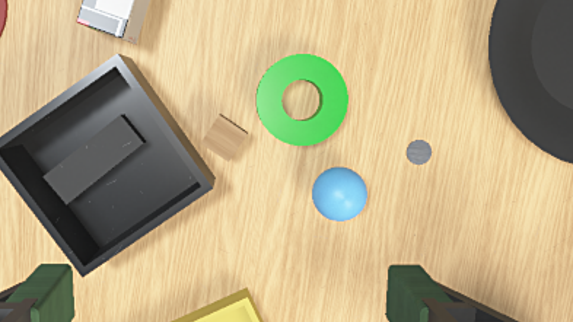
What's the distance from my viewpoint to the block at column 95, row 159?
about 41 cm
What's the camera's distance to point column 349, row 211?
about 41.2 cm
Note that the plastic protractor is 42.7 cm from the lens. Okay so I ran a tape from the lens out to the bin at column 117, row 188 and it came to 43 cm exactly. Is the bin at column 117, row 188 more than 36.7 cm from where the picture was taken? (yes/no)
yes
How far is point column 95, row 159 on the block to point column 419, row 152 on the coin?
about 25.8 cm
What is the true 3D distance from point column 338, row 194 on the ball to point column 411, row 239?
about 9.4 cm
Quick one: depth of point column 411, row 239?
about 46.1 cm
